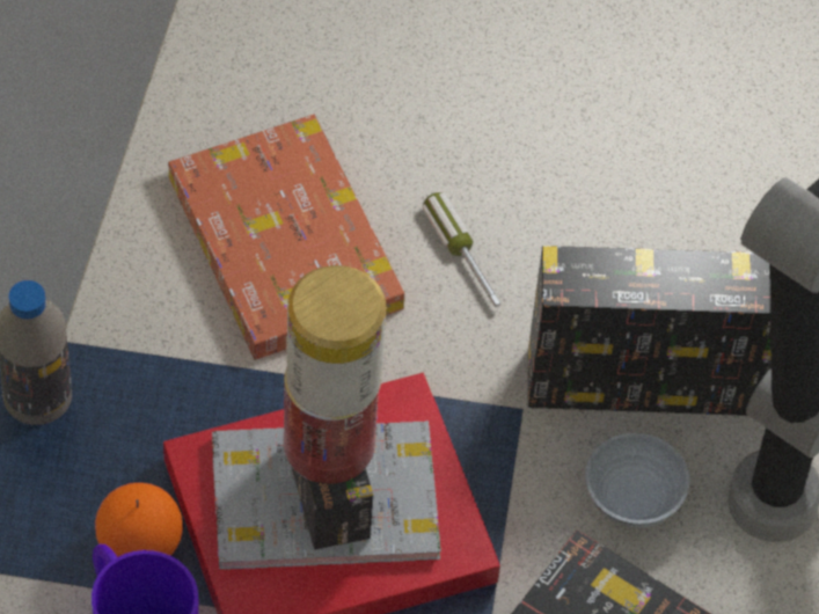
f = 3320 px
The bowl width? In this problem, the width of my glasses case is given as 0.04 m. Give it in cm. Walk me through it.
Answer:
Distance ≈ 278.3 cm
Edges: (586, 480), (688, 480)
Apparent size = 688 - 586 = 102 px
Actual size = distance · apparent size / focal length = 278.3 · 102 / 3320 = 8.6 cm
